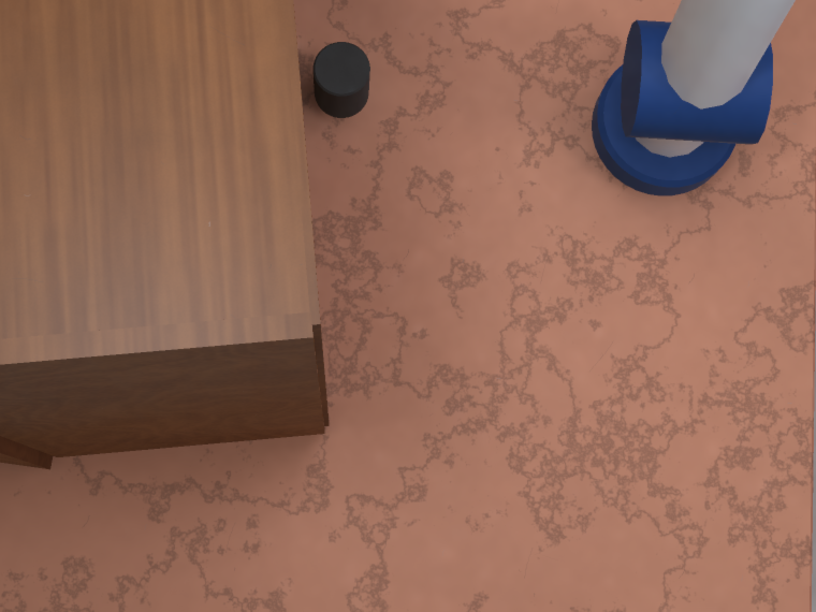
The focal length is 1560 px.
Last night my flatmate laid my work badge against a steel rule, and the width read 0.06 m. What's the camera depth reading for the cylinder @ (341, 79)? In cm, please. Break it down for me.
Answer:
Actual size ≈ 3.9 cm
Opposite edges: (314, 79), (368, 79)
Apparent size = 368 - 314 = 54 px
Depth = focal length * actual size / apparent size = 1560 * 3.9 / 54 = 112.7 cm
